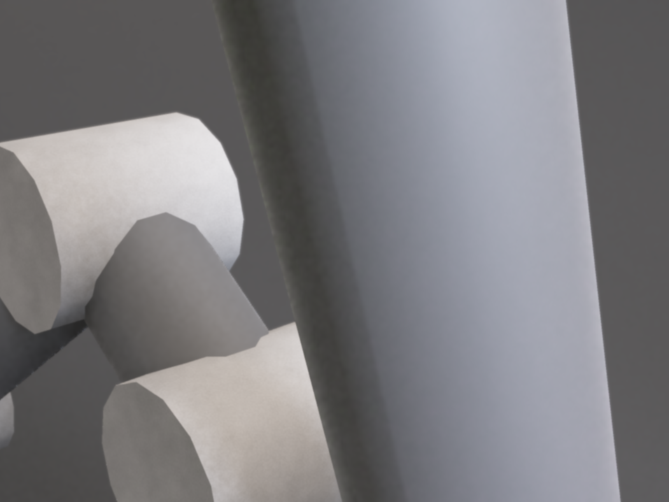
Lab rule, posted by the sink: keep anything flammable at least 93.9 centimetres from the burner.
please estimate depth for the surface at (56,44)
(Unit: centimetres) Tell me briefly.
267.4 centimetres, roughly.
